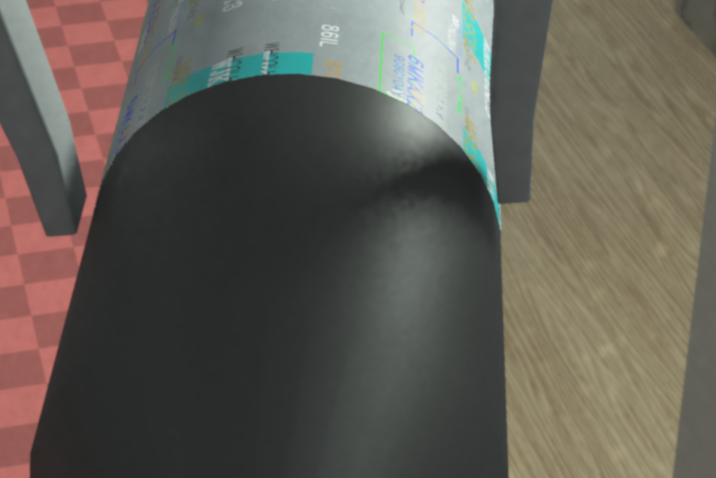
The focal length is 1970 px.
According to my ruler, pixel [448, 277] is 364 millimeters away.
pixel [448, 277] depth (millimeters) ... 364
